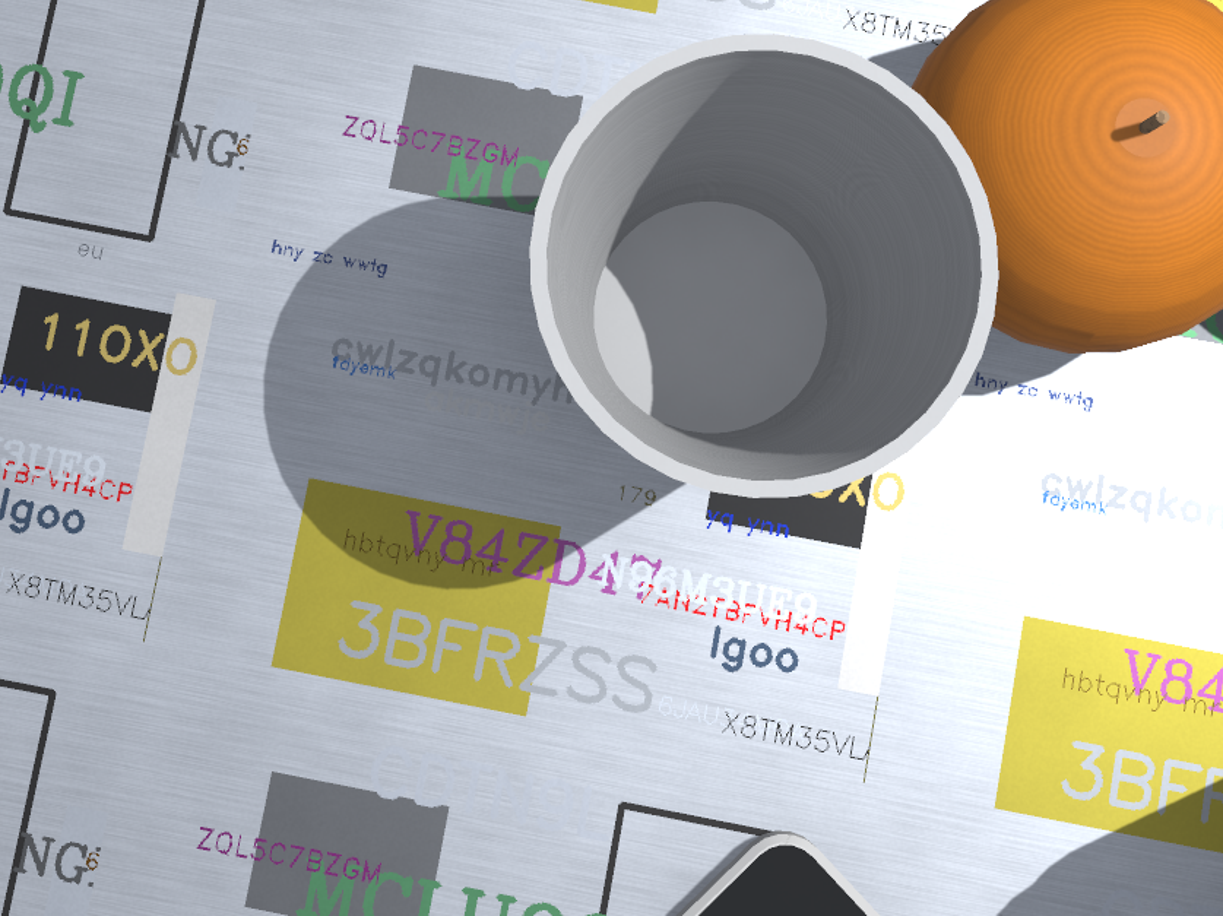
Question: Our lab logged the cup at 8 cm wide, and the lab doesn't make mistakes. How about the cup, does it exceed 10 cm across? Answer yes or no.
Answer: No.

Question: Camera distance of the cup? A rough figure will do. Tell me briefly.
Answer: Depth: 43 cm.

